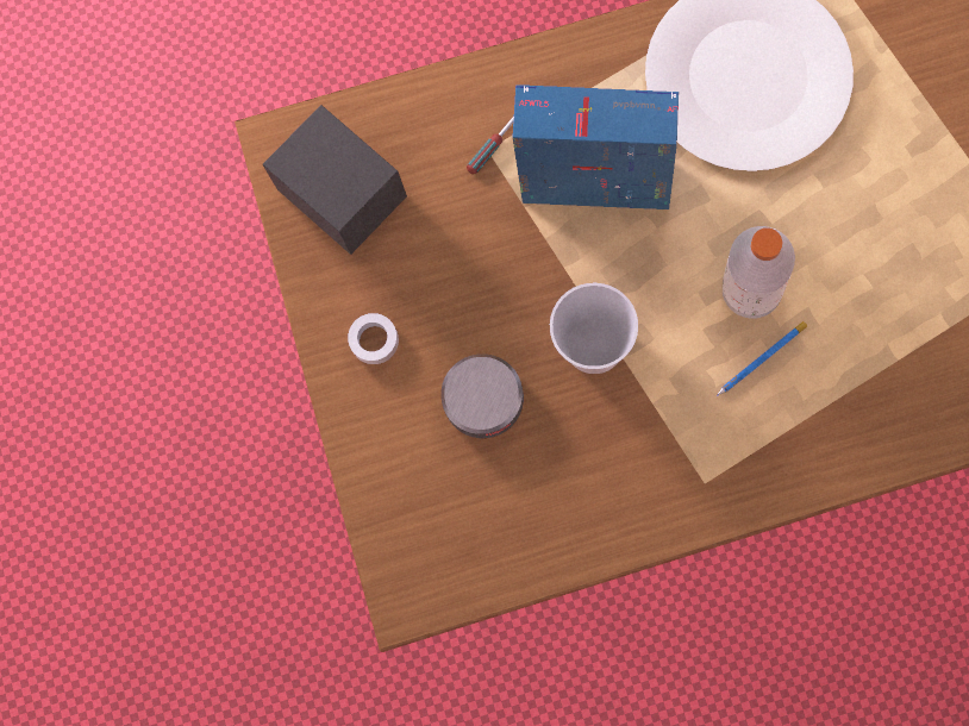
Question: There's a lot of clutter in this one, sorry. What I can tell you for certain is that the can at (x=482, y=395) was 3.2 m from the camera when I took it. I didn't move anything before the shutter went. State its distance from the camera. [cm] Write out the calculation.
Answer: Depth: about 320.0 cm (given)
No estimate is needed, so the answer is 320.0 cm.
